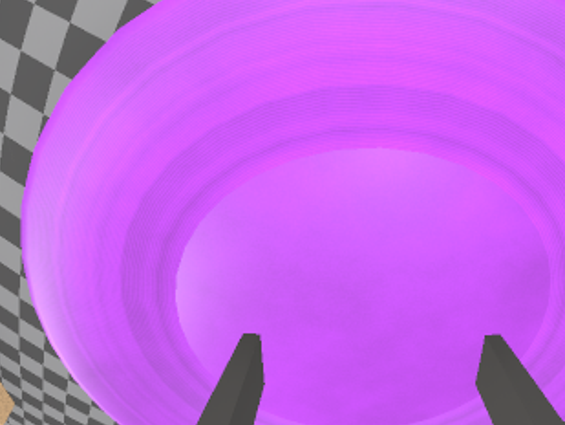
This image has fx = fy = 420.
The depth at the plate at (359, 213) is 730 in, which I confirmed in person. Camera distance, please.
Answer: It looks closer to 4.6 in, so I'd double-check that 730 in.
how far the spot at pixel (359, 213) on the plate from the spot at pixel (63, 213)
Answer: ~3.5 in
